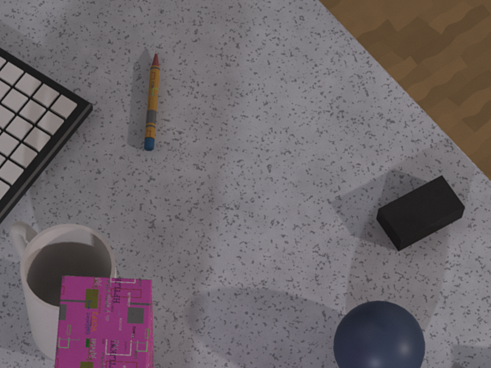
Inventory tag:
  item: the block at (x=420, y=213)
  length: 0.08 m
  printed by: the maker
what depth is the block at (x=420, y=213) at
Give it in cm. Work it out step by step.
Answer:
True size = 8.0 cm (as stated)
Opposite edges: (385, 231), (455, 194)
Apparent size = sqrt((455 - 385)^2 + (231 - 194)^2) = 79 px
Focal length ≈ 1810 px
Distance = focal length * true size / apparent size = 1810 * 8.0 / 79 = 183.3 cm
